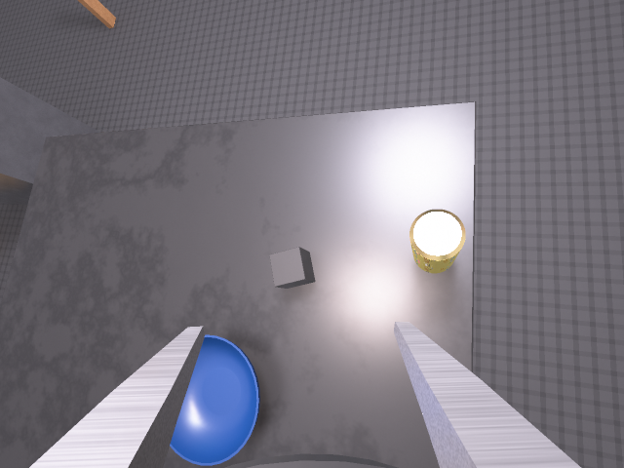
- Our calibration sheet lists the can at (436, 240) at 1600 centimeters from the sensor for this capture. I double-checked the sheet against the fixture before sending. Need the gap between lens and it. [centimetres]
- Roughly 33.3 centimeters. The 1600 centimeters figure must have the wrong number or unit.
